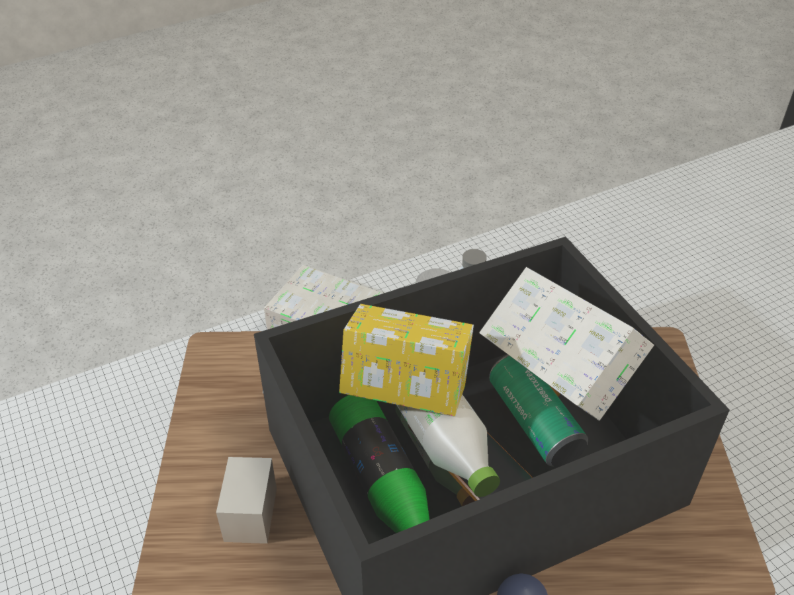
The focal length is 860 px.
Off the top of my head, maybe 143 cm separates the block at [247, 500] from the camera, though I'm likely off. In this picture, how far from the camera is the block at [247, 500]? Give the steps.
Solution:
Real size ≈ 9.2 cm
Opposite edges: (239, 542), (253, 457)
Apparent size = √((253 - 239)² + (542 - 457)²) = 86 px
Depth = focal length · real size / apparent size = 860 · 9.2 / 86 = 92.0 cm
